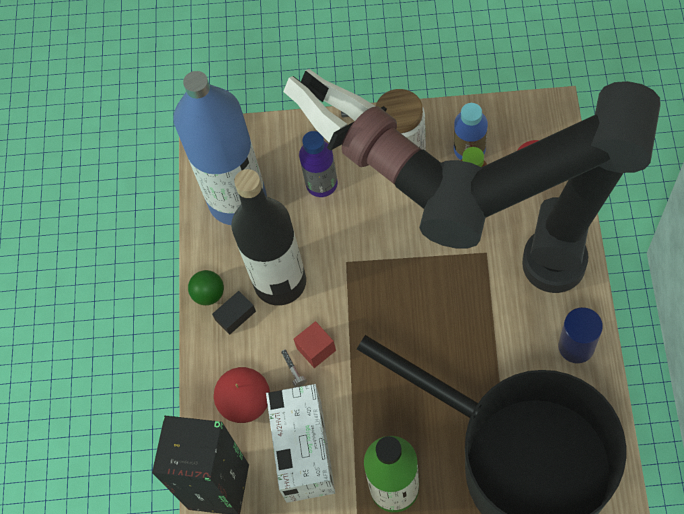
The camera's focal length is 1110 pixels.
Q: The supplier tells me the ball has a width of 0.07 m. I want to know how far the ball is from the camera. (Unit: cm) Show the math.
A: Physical size = 7.0 cm, as given
Endpoints: (187, 287), (223, 287)
Size in pixels = 223 - 187 = 36 px
Depth = focal length * physical size / size in pixels = 1110 * 7.0 / 36 = 215.8 cm
